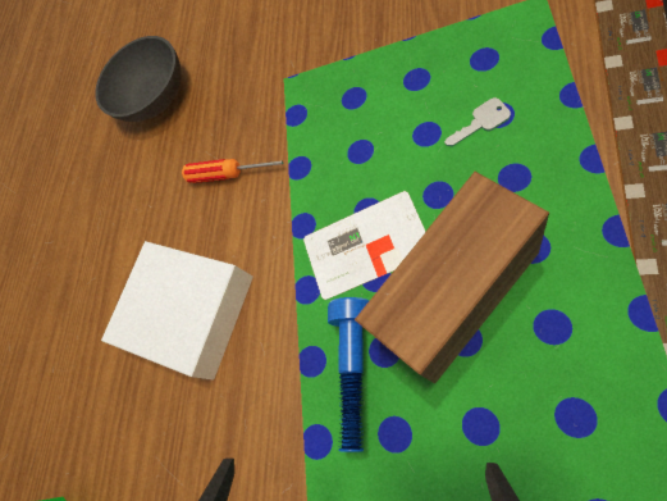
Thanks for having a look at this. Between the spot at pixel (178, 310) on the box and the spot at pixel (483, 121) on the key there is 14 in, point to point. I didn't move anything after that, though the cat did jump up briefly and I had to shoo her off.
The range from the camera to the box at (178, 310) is 18 in.
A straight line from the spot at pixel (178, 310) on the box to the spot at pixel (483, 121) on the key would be 14 in long.
